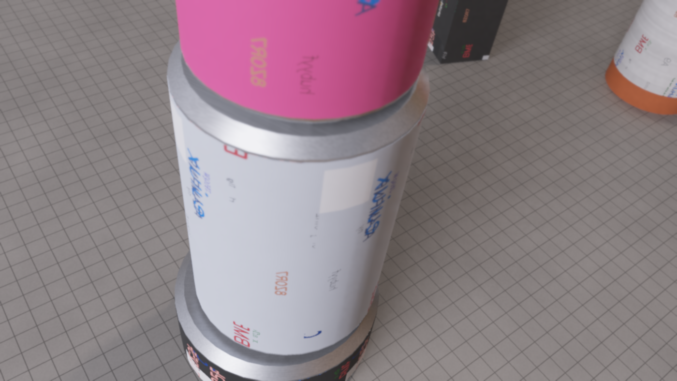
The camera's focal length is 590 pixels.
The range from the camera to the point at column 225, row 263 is 18.4 cm.
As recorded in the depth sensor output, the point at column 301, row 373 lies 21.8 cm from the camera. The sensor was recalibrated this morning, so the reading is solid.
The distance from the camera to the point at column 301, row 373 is 21.8 cm.
